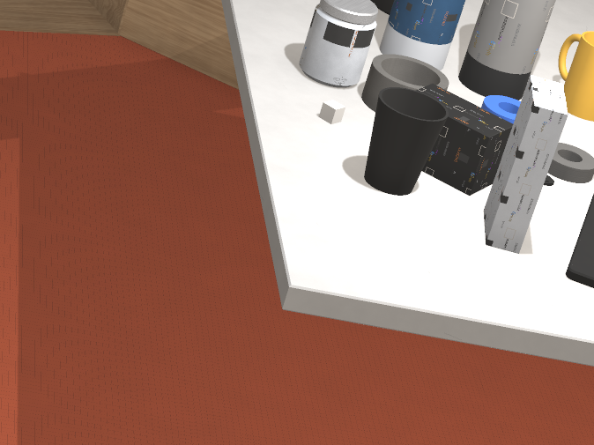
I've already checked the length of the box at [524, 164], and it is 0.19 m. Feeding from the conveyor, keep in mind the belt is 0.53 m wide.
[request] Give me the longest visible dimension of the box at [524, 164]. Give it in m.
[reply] 0.19 m
